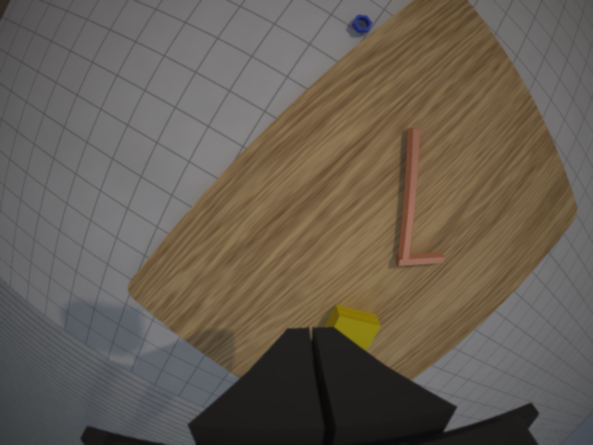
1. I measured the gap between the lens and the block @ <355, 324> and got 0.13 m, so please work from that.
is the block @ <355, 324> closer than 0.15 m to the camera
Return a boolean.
True
